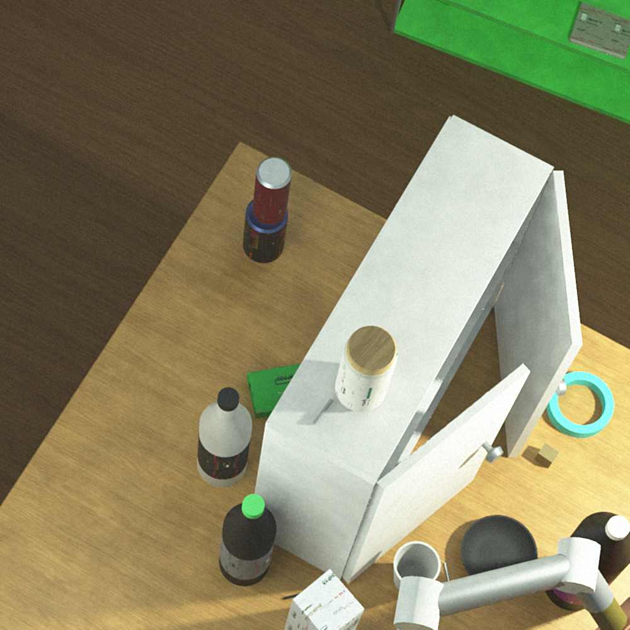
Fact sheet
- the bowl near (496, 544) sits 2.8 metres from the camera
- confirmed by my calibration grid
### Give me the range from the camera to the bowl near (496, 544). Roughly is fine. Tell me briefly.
Measured from the camera, the bowl near (496, 544) is 2.8 metres away.

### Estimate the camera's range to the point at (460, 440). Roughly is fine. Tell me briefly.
Measured from the camera, the point at (460, 440) is 2.4 metres away.

